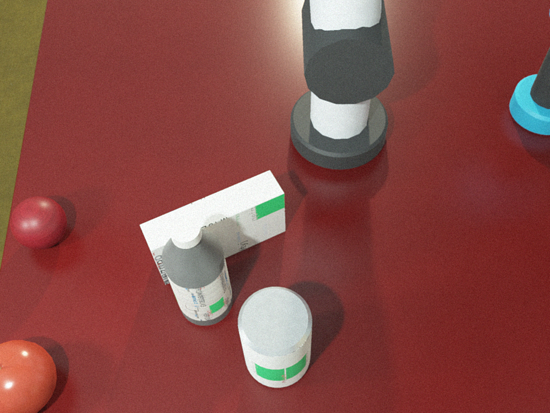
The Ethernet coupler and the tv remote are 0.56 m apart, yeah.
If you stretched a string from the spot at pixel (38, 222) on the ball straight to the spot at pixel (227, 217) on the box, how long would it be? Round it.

0.23 m.

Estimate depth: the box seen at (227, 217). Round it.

0.69 m.

